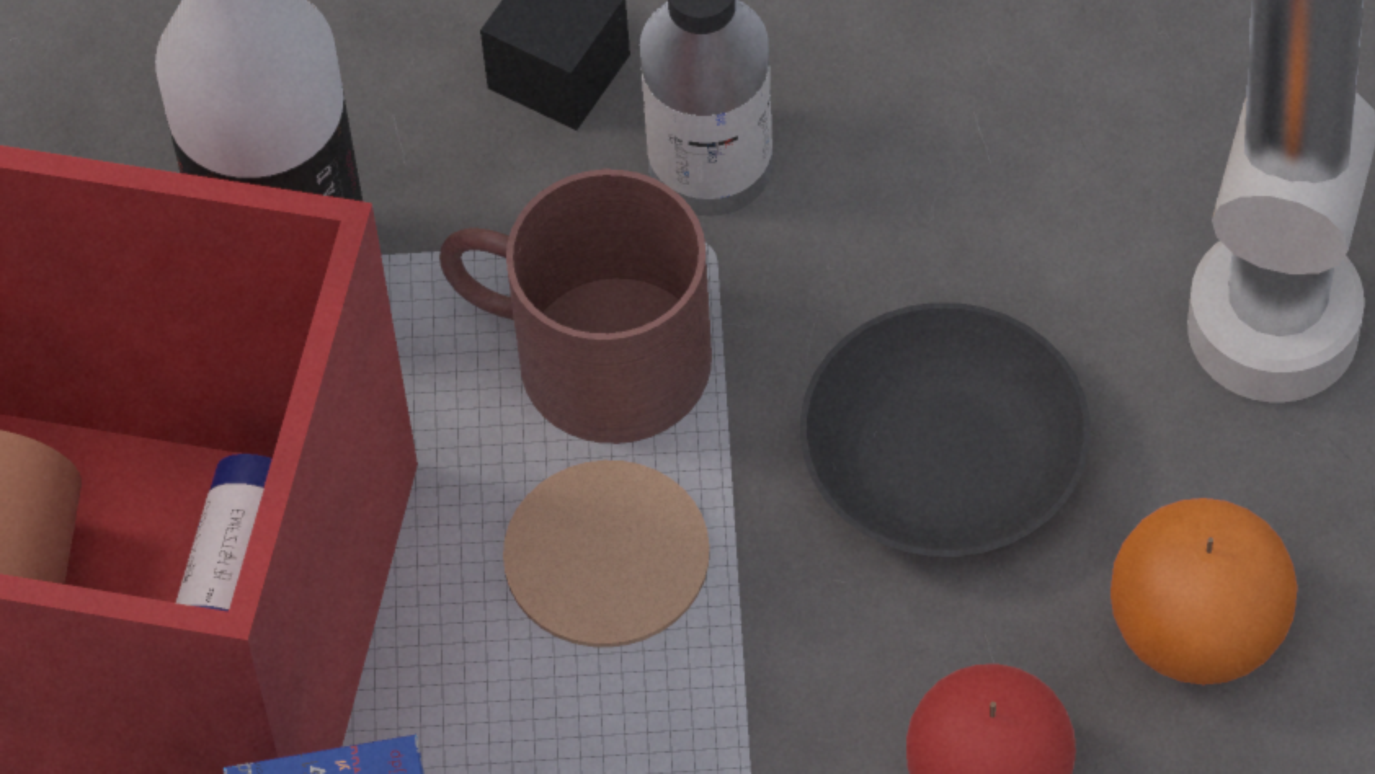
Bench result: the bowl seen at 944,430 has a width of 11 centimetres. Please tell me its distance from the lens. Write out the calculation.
Real size = 11.0 cm (from the question)
Endpoints: (800, 429), (1090, 429)
Apparent size = 1090 - 800 = 290 px
Focal length ≈ 4490 px
Distance from the camera = focal length · real size / apparent size = 4490 · 11.0 / 290 = 170.3 cm
